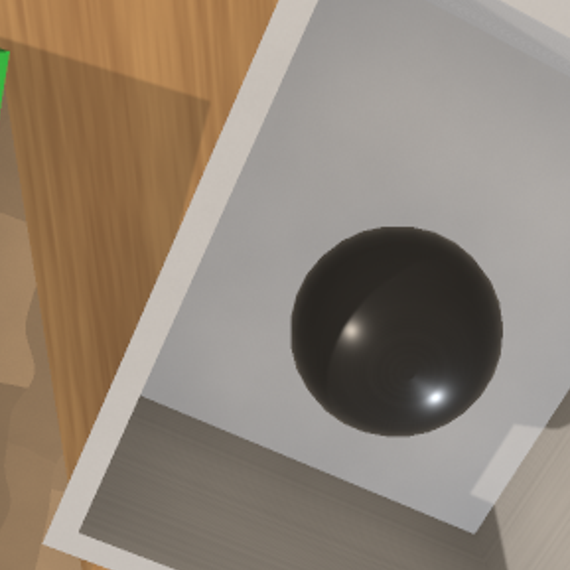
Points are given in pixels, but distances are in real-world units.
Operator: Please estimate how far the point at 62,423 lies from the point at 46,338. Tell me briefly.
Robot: Just about 33 mm.
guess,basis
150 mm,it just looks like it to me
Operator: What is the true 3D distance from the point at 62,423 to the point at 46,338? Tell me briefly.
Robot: Straight line: 33 mm.
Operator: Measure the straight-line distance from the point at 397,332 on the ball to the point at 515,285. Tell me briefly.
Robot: Straight line: 78 mm.
